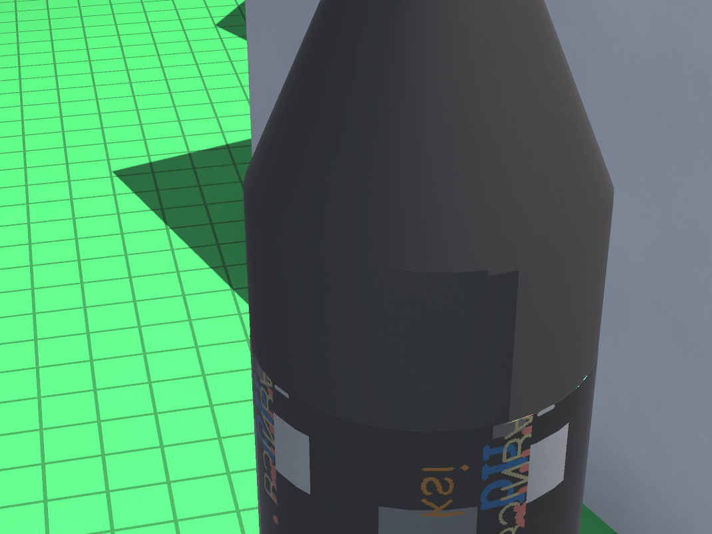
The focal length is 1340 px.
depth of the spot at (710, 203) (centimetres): 38
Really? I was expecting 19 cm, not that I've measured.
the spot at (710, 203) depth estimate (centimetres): 38
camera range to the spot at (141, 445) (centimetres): 50
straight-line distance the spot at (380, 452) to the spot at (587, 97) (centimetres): 19
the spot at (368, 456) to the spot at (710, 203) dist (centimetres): 16
